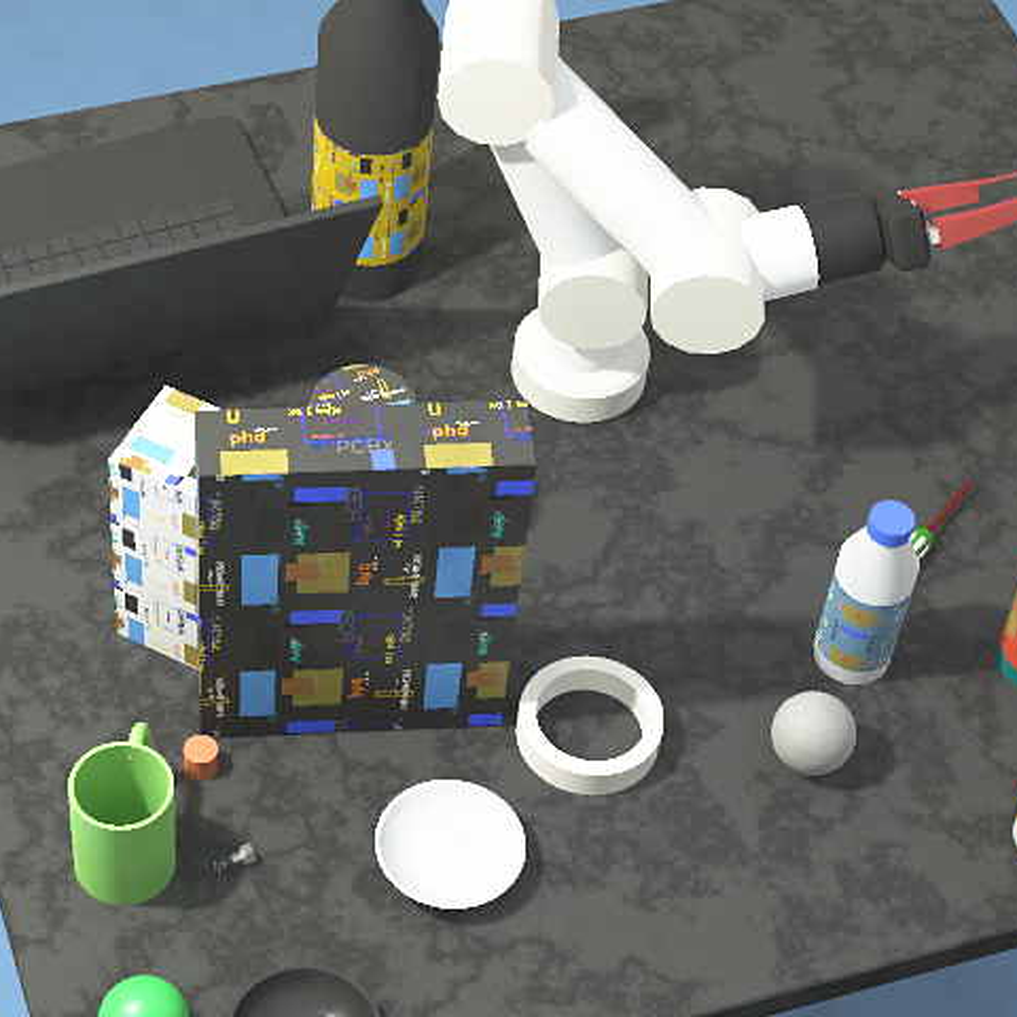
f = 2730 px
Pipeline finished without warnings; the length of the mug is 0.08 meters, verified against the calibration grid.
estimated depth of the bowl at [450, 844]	1.38 meters.
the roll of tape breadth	0.07 meters.
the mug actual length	0.08 meters.
